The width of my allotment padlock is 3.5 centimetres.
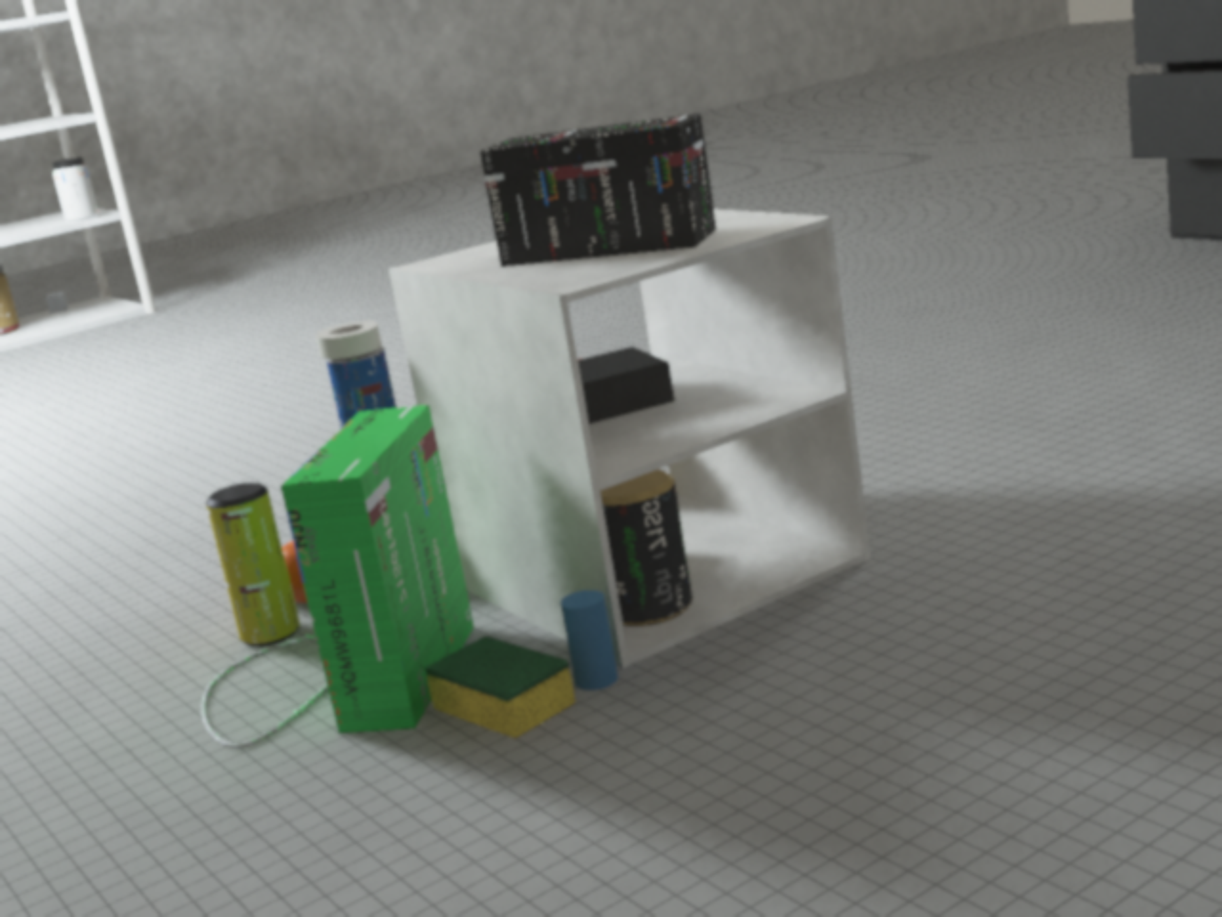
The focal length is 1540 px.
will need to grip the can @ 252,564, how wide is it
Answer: Maybe 5 centimetres.
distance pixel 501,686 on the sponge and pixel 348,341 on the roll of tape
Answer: About 39.8 centimetres, straight-line.
